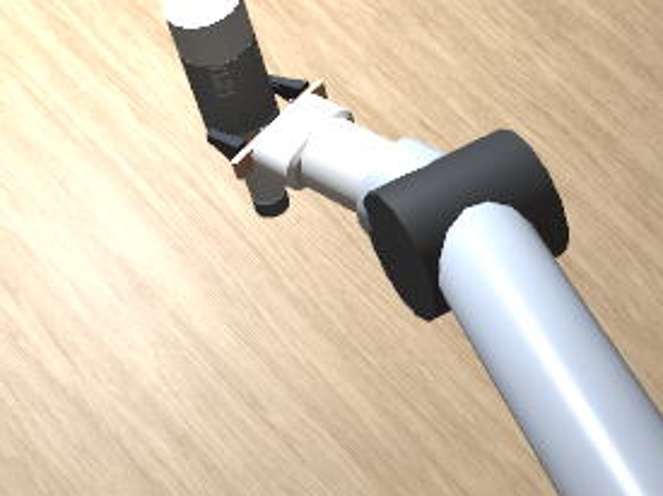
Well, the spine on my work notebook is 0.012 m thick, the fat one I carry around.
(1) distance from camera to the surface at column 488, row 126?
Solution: 1.72 m
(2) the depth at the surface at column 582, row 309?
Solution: 1.2 m
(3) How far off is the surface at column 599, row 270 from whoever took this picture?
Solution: 1.65 m
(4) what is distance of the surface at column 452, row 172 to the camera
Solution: 1.31 m
